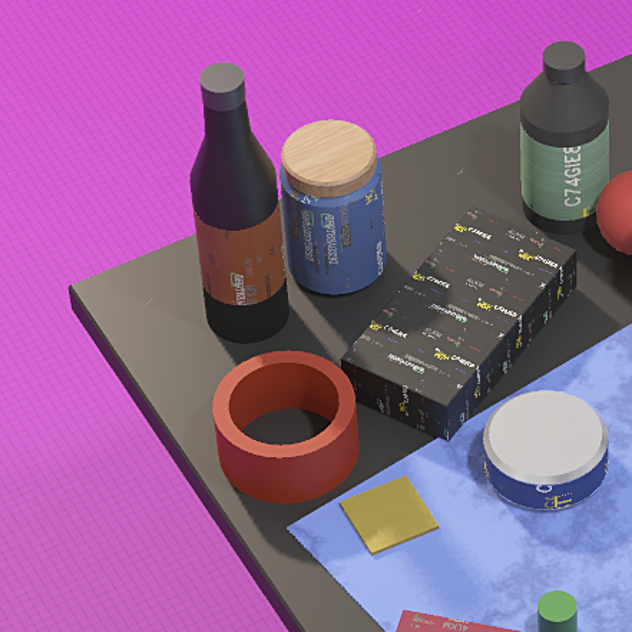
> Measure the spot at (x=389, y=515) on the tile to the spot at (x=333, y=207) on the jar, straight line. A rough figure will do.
0.2 meters
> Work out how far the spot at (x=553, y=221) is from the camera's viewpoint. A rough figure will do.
2.5 meters
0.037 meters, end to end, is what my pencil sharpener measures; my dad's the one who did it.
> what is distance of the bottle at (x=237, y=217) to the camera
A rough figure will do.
2.4 meters
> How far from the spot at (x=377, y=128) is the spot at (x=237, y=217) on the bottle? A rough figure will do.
1.2 meters
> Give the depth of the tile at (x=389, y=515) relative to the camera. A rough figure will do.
2.3 meters
